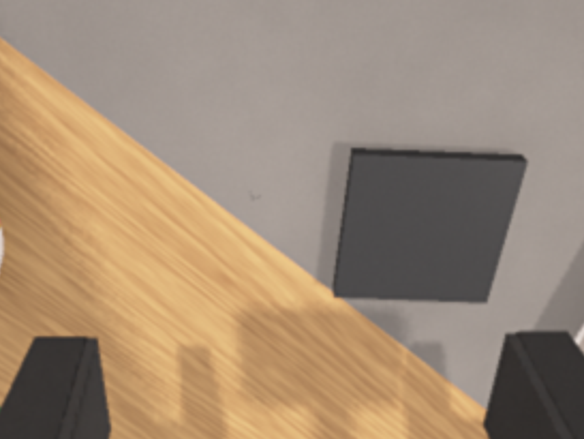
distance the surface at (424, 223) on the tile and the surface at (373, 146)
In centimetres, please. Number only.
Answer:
2.9
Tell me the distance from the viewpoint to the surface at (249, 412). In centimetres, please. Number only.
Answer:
25.7
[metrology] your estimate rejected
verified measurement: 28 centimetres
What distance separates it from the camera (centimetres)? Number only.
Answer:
28
